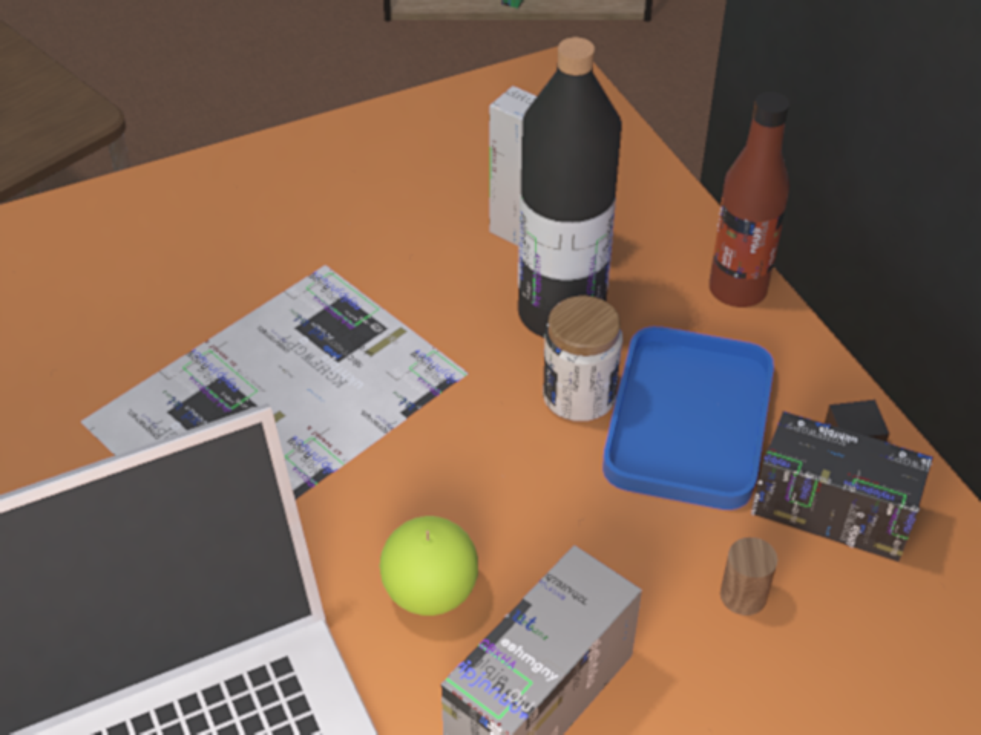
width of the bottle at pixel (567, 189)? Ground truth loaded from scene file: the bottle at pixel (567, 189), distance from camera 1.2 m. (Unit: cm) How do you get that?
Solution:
Depth: about 120.0 cm (your figure)
Endpoints: (520, 187), (615, 189)
Apparent size = sqrt((615 - 520)^2 + (189 - 187)^2) = 95 px
Focal length: about 1420 px
True size = depth * apparent size / focal length = 120.0 * 95 / 1420 = 8.0 cm
